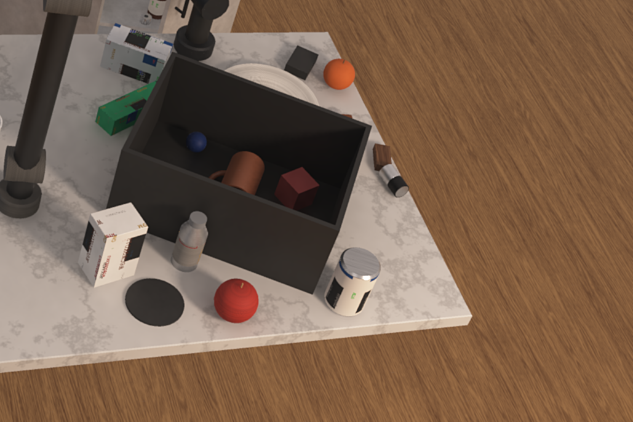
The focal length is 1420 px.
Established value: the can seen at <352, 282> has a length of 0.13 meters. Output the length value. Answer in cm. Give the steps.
Actual size = 13.0 cm (given)
So the length is 13.0 cm.
